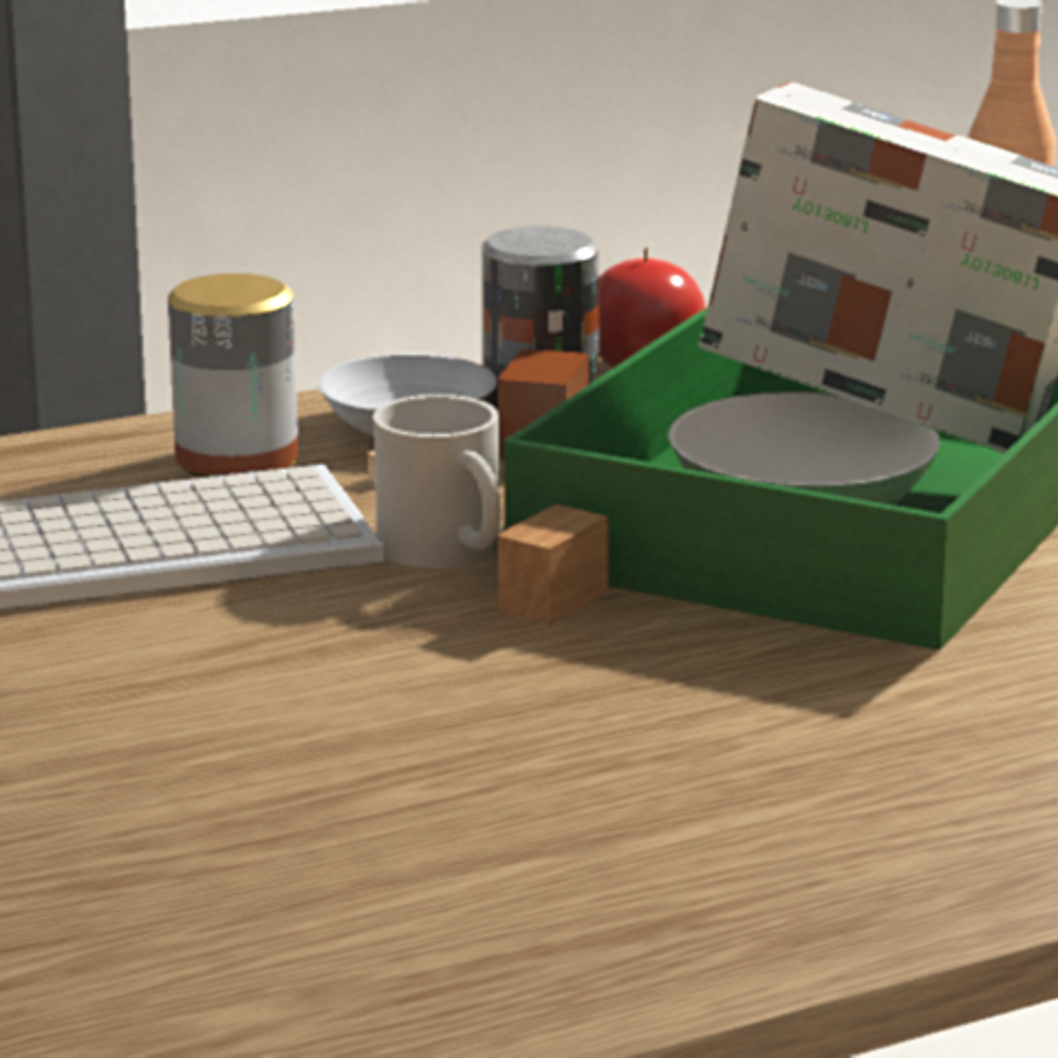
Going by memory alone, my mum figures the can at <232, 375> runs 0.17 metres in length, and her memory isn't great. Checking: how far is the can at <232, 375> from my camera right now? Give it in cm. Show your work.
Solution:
True span ≈ 11.9 cm
Endpoints: (228, 273), (237, 471)
Span in the image = √((237 − 228)² + (471 − 273)²) = 198 px
Focal length ≈ 3080 px
Depth = focal length × true span / span in the image = 3080 × 11.9 / 198 = 185.1 cm
